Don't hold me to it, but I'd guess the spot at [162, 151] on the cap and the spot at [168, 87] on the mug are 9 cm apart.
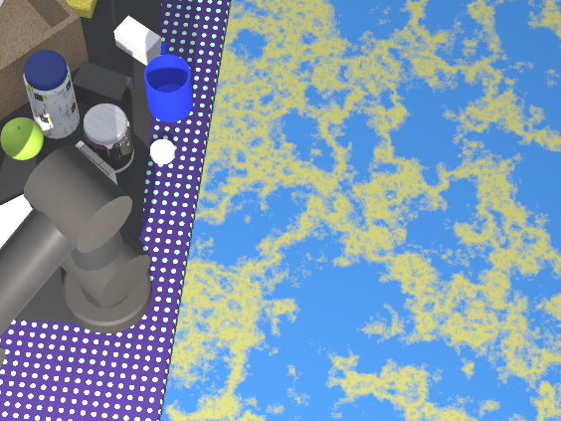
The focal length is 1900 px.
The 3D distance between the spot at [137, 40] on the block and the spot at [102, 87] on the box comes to 10 cm.
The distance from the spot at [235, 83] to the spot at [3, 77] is 93 cm.
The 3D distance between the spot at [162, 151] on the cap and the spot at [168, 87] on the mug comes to 11 cm.
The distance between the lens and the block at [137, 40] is 276 cm.
